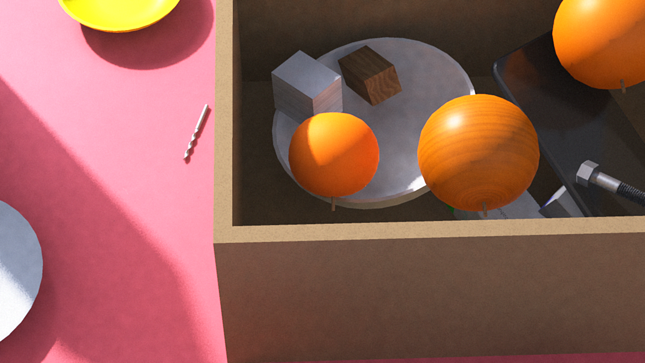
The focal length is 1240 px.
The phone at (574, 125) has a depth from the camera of 35.4 inches.
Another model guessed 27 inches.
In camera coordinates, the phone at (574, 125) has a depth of 35.4 inches.
